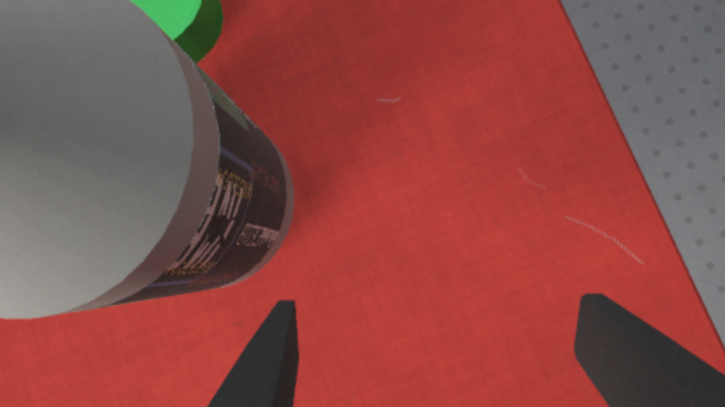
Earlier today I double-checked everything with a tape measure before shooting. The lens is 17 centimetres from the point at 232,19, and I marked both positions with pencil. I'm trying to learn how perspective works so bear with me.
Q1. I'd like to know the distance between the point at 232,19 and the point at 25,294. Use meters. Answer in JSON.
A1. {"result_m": 0.122}

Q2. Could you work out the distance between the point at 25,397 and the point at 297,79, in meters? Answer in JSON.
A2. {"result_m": 0.134}

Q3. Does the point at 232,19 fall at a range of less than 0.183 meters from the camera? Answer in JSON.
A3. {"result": true}

